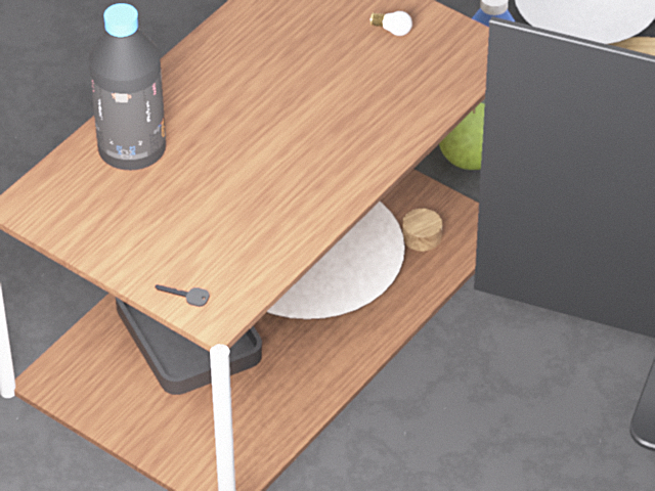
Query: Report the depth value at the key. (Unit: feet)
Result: approximately 7.6 ft
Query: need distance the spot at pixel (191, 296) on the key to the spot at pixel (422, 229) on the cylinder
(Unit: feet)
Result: approximately 1.5 ft
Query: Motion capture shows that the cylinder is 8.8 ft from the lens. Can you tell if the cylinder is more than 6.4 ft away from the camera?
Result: yes
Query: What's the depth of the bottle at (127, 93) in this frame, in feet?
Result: approximately 7.7 ft
